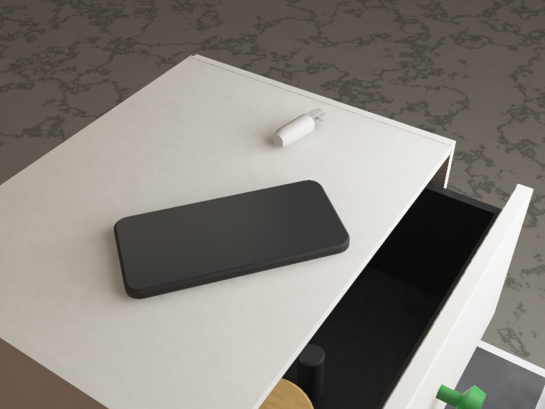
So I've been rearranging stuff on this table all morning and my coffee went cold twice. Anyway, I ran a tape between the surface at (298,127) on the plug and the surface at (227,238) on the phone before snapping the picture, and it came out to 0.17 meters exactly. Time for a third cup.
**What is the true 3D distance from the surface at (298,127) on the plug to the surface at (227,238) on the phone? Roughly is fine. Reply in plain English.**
Straight line: 0.17 meters.

